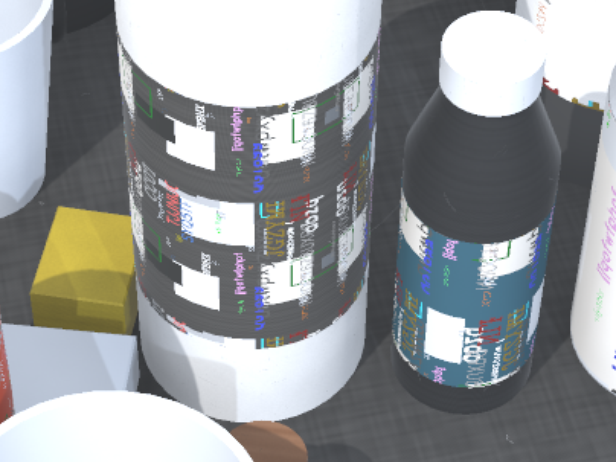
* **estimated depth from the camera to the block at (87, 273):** 74 cm
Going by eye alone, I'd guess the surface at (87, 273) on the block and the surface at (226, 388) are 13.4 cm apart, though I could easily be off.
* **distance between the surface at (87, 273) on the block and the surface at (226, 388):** 6.3 cm
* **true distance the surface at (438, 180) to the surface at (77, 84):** 21.6 cm
